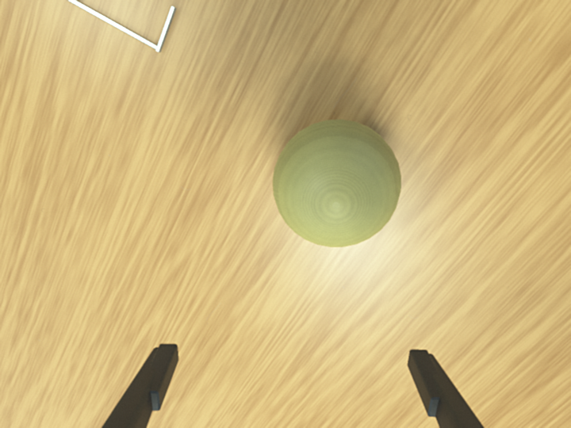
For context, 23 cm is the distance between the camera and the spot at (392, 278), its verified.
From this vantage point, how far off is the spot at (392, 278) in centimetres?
23 cm.
